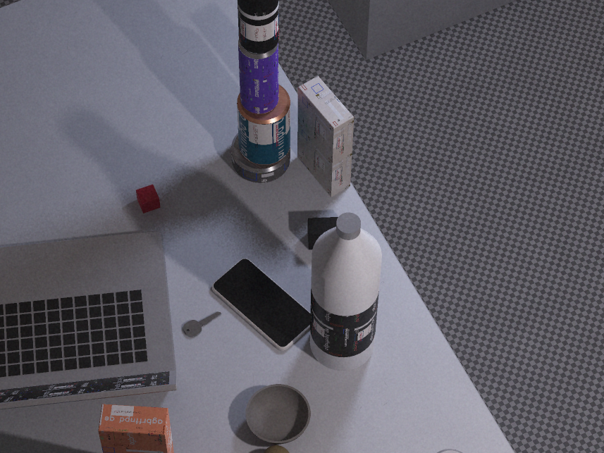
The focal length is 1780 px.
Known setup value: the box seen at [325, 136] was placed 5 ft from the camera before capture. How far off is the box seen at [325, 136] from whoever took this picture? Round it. 5 ft.
